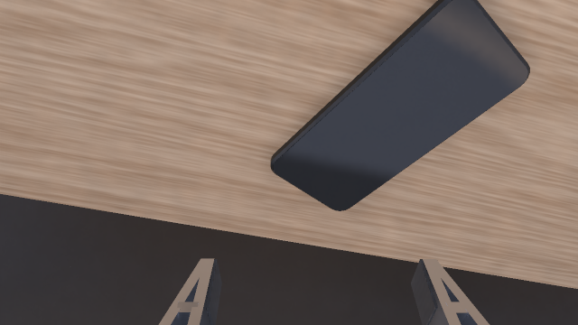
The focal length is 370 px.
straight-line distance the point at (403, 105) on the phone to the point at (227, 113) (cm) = 10.8
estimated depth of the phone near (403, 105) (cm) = 22.3
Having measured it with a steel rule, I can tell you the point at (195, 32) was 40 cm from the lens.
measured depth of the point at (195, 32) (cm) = 40
